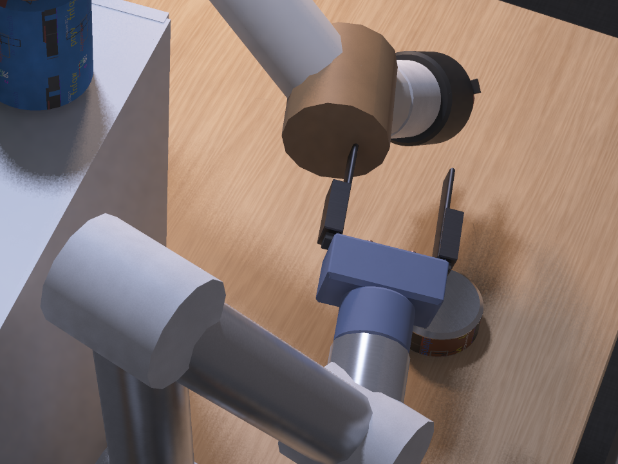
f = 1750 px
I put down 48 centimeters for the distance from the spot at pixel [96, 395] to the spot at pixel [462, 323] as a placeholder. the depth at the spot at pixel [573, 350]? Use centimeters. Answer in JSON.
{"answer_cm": 161}
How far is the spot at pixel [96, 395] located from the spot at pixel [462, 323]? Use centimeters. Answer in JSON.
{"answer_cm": 35}
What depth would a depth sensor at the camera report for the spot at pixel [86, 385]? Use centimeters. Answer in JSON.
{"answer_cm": 137}
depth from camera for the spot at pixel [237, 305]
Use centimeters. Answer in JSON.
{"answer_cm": 161}
